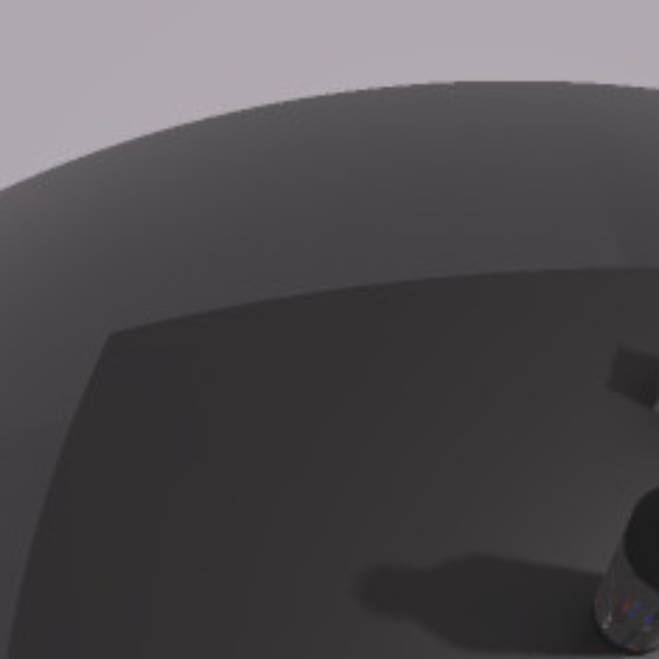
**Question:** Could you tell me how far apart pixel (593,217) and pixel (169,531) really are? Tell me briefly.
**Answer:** approx 222.4 cm

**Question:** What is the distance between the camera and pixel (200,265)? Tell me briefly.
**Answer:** The camera is 237.9 cm from pixel (200,265).

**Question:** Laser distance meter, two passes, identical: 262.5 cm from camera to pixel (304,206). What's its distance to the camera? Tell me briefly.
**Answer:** The depth is 262.5 cm.

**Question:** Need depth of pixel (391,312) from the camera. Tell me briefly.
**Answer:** Depth: 60.9 cm.

